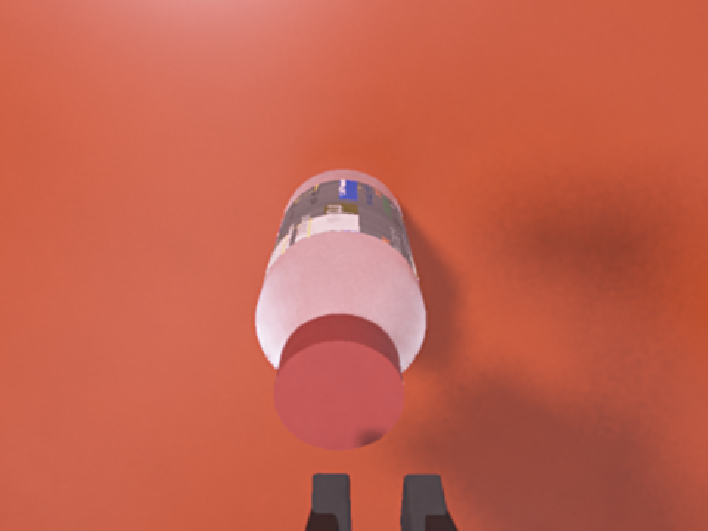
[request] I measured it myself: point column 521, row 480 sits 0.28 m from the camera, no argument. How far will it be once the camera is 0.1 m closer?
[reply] That comes to 0.18 m.
